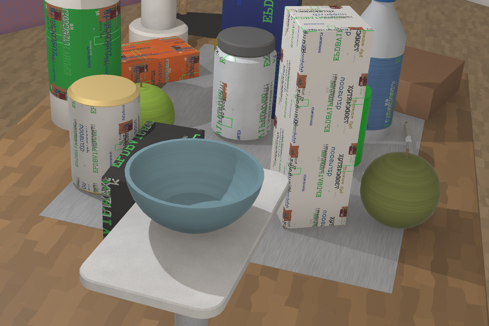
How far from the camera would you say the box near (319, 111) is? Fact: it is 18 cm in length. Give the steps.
Physical size = 18.0 cm (as stated)
Opposite edges: (310, 227), (330, 5)
Size in pixels = sqrt((330 - 310)^2 + (227 - 5)^2) = 223 px
Focal length ≈ 780 px
Depth = focal length * physical size / size in pixels = 780 * 18.0 / 223 = 63.0 cm
